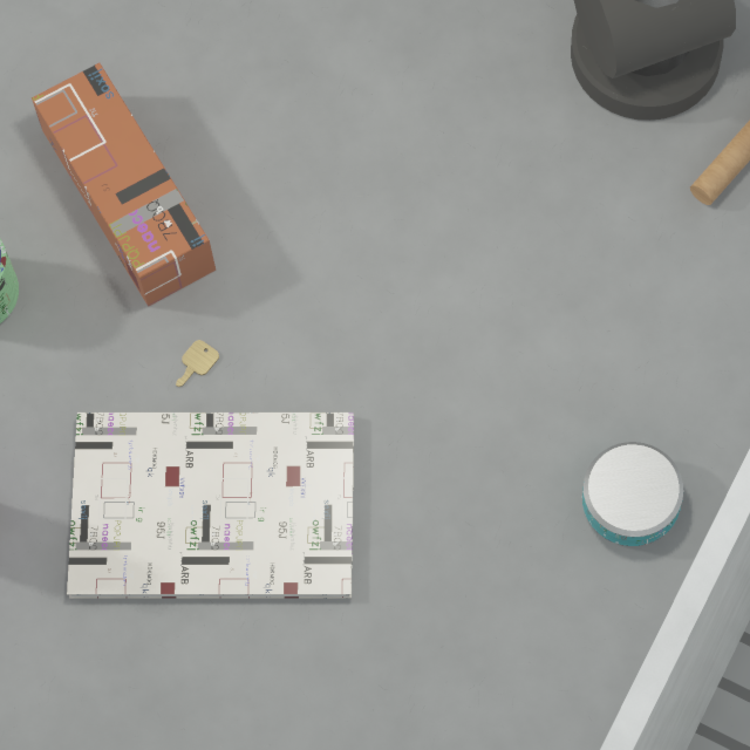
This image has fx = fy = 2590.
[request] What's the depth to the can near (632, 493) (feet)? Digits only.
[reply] 7.2
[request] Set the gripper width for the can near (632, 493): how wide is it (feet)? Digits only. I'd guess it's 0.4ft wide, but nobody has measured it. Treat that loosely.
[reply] 0.3
